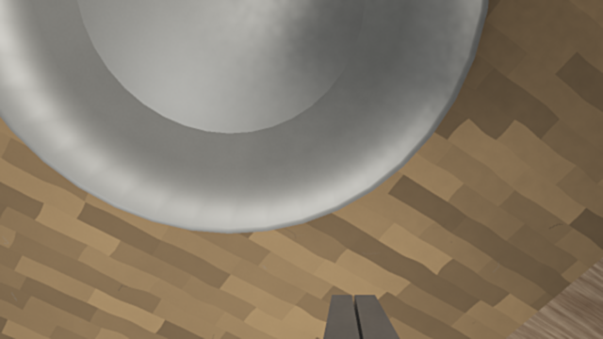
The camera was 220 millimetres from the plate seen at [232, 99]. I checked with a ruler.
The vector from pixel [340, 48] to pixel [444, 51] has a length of 45 millimetres.
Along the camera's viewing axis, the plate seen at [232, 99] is 220 millimetres out.
